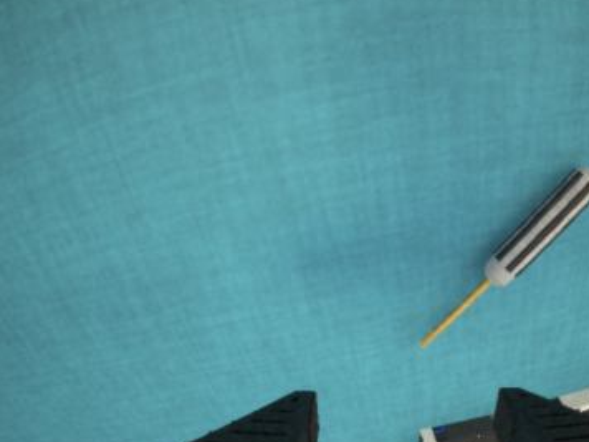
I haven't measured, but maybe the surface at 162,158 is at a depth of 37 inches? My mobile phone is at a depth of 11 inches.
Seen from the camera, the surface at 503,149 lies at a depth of 7 inches.
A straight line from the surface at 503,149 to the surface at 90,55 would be 7 inches long.
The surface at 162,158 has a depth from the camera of 7 inches.
